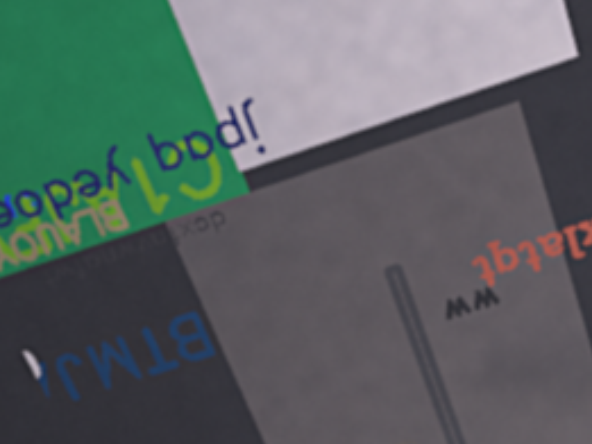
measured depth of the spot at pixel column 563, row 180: 0.161 m
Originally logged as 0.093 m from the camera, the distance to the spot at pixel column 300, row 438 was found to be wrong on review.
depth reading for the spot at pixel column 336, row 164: 0.166 m
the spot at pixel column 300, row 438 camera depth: 0.187 m
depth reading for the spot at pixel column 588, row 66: 0.154 m
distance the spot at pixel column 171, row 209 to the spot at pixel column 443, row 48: 0.071 m
